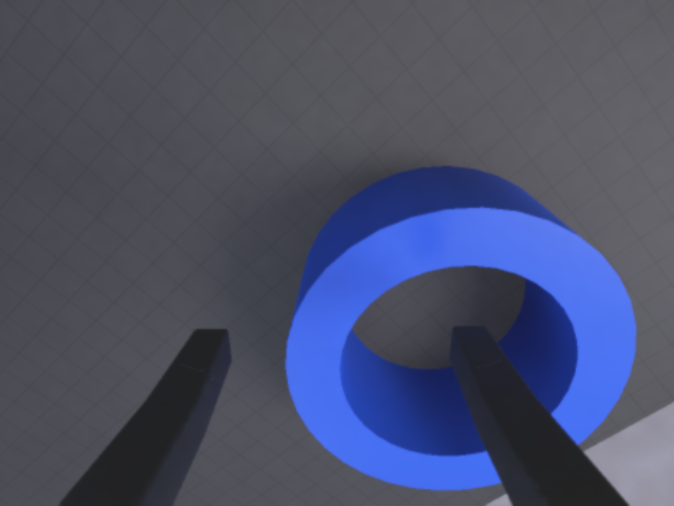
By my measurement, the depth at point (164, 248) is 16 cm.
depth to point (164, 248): 16 cm
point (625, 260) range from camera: 15.6 cm
